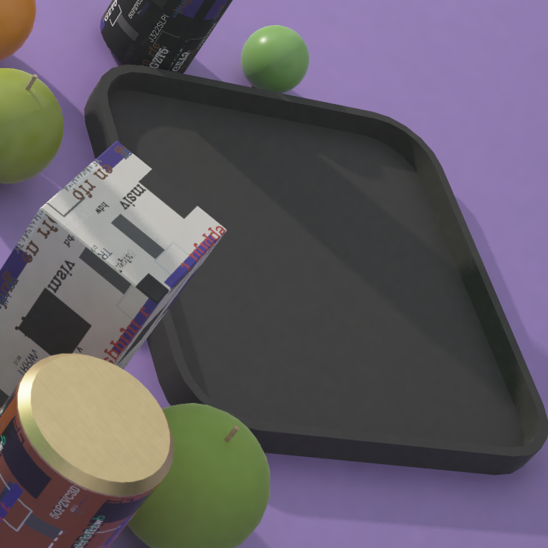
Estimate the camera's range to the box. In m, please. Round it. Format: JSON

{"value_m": 0.9}

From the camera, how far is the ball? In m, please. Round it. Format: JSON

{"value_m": 1.22}

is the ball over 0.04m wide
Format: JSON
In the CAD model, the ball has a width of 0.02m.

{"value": false}

